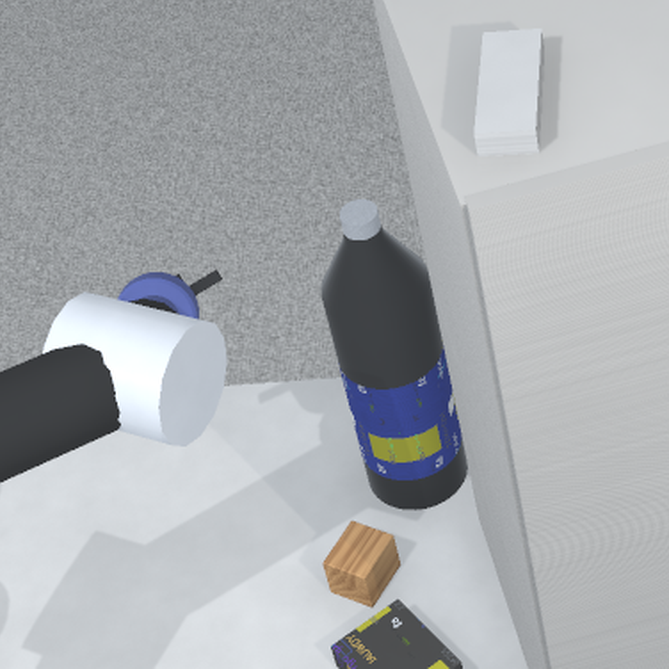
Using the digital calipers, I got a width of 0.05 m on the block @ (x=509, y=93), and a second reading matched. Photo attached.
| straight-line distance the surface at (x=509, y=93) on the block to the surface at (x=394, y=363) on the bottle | 0.68 m |
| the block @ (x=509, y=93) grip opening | 0.05 m |
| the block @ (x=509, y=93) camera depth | 1.64 m |
